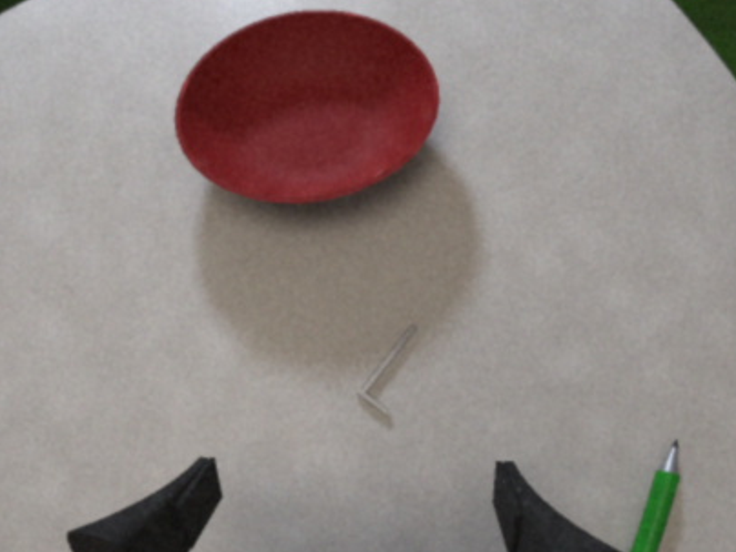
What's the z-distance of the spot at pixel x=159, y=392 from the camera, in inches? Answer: Around 8.2 inches
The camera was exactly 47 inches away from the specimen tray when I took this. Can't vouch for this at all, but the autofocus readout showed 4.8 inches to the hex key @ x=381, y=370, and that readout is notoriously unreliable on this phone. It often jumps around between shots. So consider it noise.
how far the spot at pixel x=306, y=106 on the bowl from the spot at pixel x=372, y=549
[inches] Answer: Around 9.3 inches
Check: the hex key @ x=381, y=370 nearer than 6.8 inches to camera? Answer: Nope
